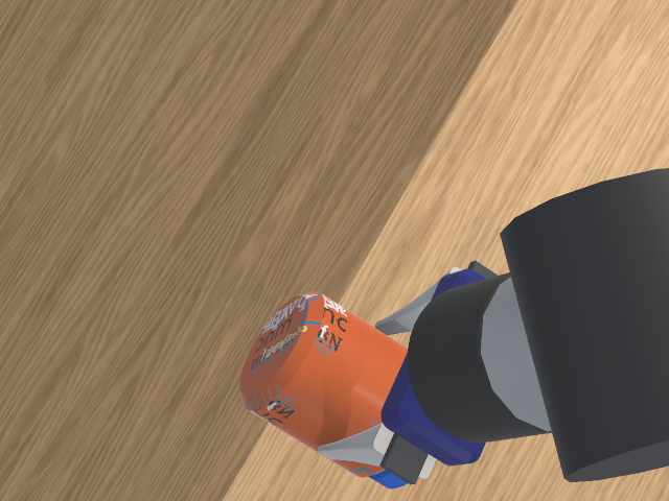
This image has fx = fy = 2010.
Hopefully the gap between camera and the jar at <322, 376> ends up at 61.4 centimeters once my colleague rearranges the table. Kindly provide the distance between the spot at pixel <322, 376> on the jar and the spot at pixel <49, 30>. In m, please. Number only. 1.46
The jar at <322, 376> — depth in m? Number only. 1.017
